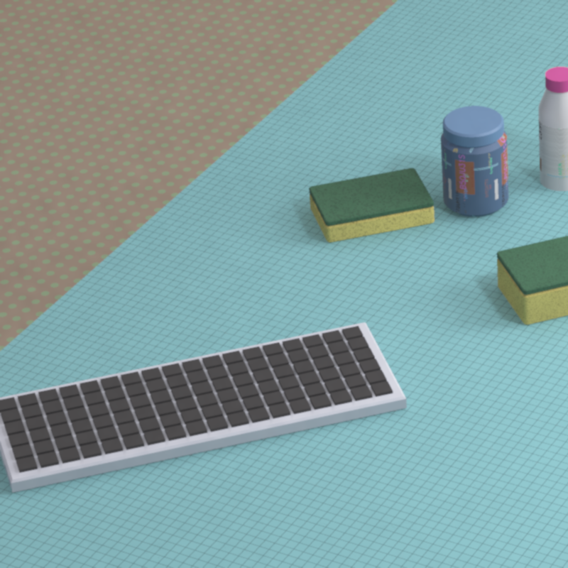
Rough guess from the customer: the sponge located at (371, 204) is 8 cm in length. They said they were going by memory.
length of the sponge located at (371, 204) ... 12 cm
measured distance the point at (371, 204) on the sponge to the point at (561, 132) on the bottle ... 20 cm
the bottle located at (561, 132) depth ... 286 cm
